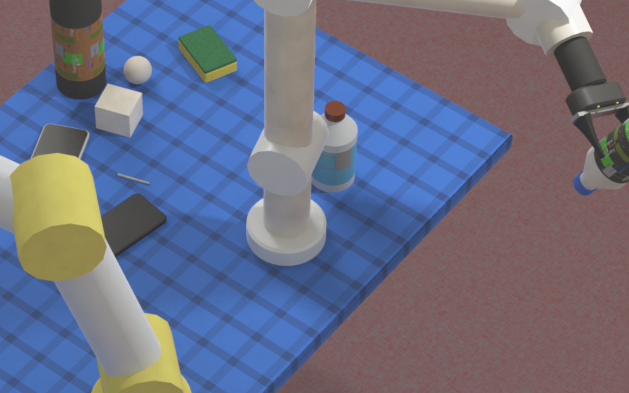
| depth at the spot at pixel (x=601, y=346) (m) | 4.07 |
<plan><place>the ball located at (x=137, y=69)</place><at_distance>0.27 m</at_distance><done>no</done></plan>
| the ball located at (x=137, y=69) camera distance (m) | 3.38 |
